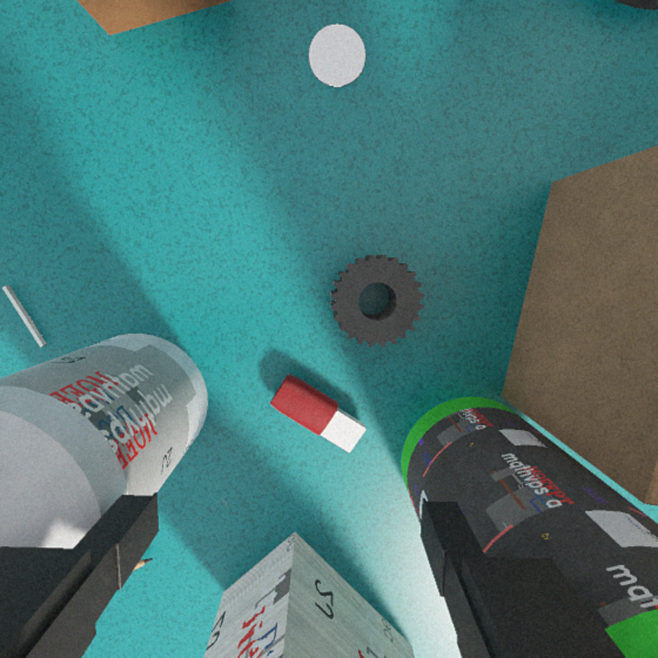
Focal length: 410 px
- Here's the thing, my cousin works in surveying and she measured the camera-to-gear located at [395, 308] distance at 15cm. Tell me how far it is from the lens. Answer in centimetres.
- 15cm.
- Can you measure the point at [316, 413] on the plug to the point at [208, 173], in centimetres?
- ~10.2cm.
